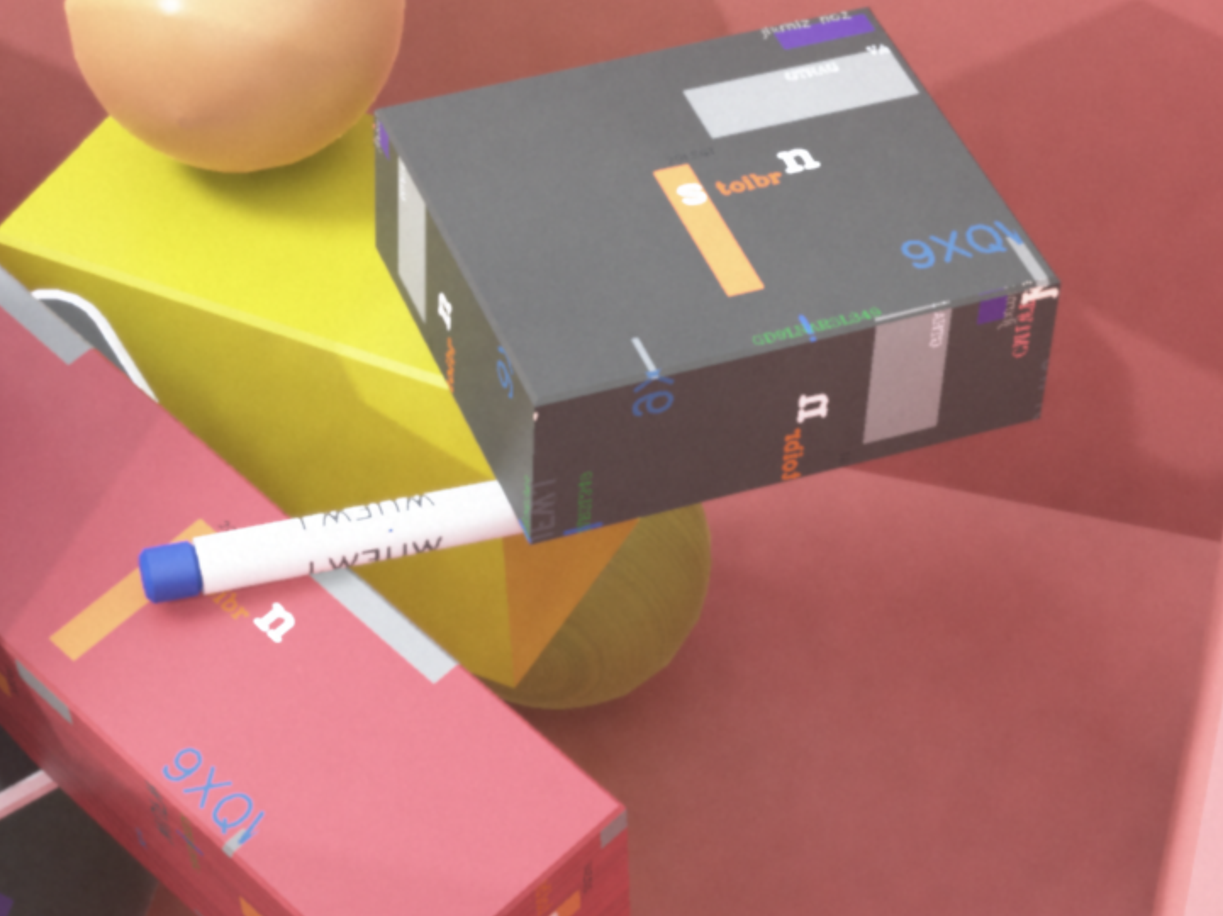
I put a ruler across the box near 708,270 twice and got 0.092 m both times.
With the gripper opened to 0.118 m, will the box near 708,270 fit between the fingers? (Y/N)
Y.

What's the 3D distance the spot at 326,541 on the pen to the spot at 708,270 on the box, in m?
0.07

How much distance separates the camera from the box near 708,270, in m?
0.582

